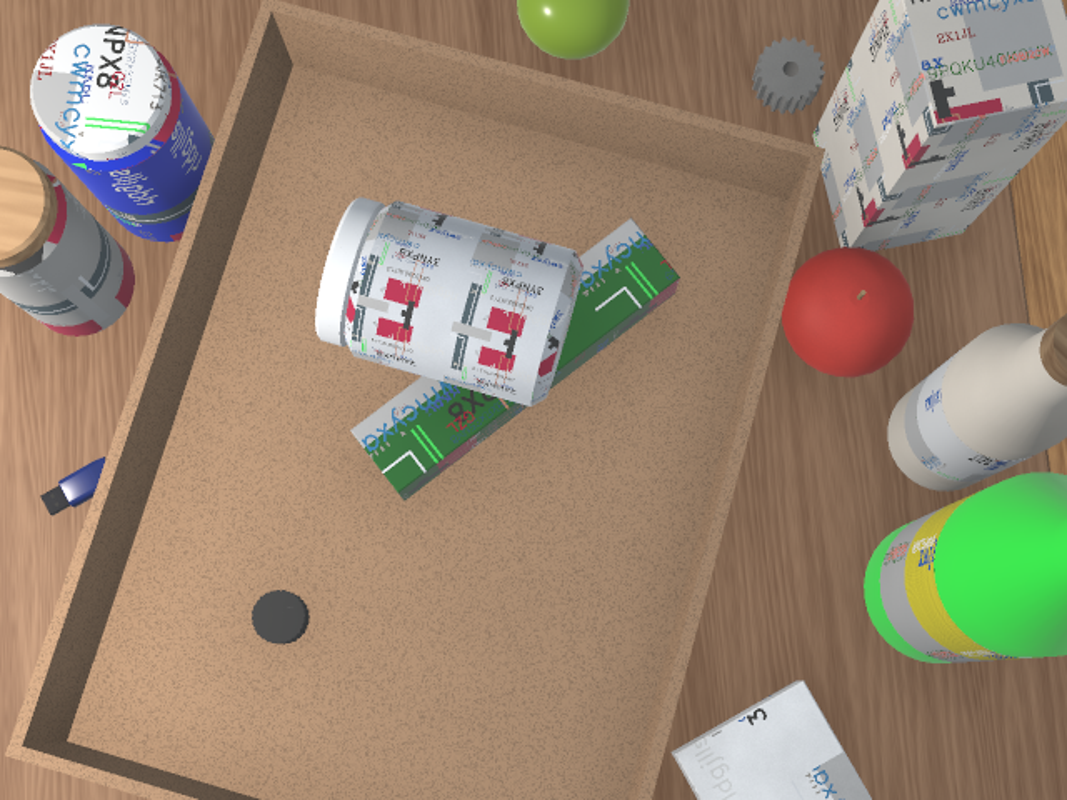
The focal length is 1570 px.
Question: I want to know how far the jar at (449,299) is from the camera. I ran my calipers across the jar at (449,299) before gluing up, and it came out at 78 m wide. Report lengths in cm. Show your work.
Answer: 78 m can't be right, so I'll go by the picture.
Actual span ≈ 7.8 cm
Opposite edges: (424, 376), (468, 220)
Span in the image = sqrt((468 - 424)^2 + (376 - 220)^2) = 162 px
Depth = focal length * actual span / span in the image = 1570 * 7.8 / 162 = 75.6 cm
